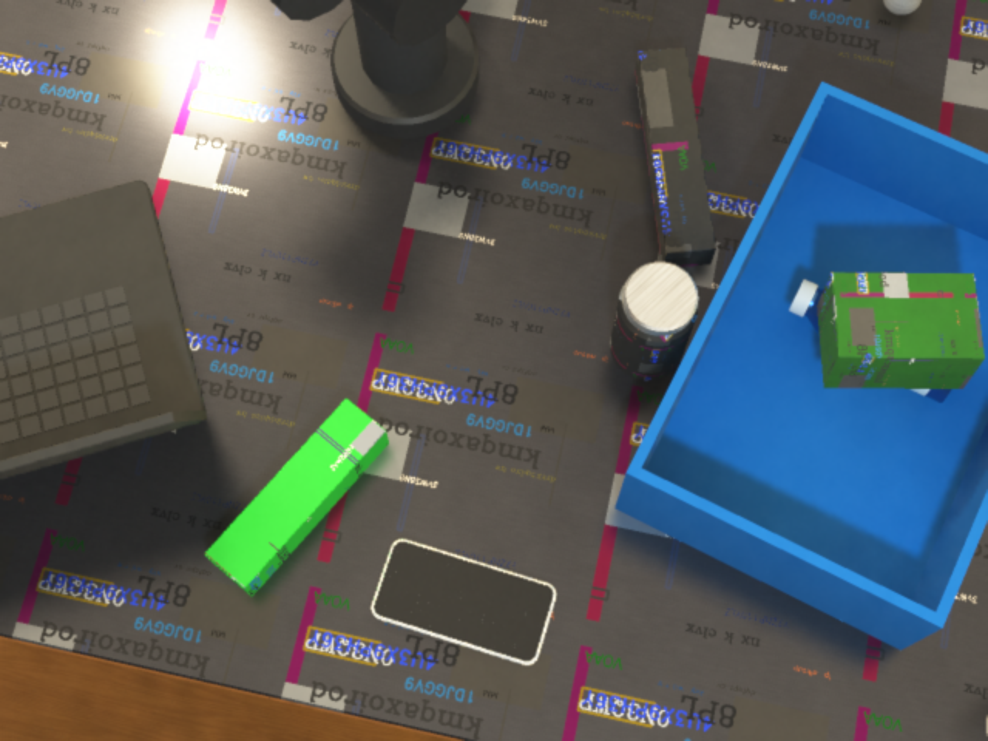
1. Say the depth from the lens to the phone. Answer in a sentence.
The phone has a depth from the camera of 121.9 centimeters.
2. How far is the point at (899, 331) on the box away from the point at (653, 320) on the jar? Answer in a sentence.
The direct distance between the point at (899, 331) on the box and the point at (653, 320) on the jar works out to 19.1 centimeters.
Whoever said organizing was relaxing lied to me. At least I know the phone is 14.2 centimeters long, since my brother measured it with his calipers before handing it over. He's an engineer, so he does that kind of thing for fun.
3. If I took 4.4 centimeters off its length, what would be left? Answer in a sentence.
That comes to 9.8 centimeters.
